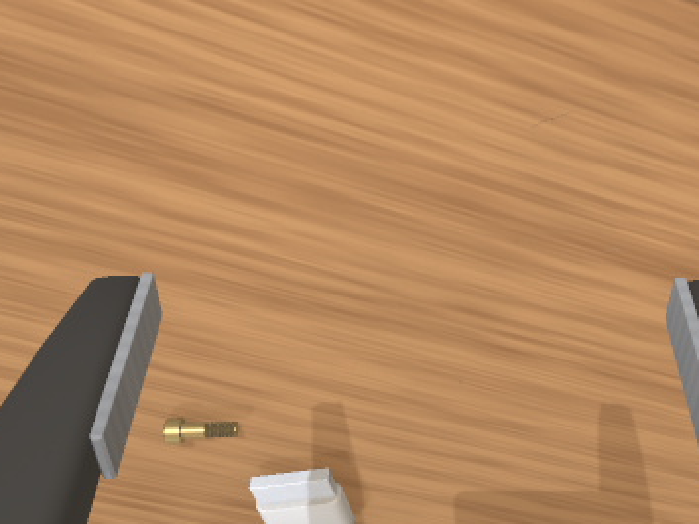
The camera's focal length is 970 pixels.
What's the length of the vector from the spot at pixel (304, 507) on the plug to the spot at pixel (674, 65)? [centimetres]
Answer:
19
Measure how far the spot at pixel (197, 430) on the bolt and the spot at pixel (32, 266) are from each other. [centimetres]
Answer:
7.3
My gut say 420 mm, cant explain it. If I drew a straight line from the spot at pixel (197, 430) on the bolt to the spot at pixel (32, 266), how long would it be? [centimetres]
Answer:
7.3
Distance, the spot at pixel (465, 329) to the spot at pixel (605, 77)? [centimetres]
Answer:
8.9
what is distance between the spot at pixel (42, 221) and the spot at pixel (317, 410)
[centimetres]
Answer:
10.1
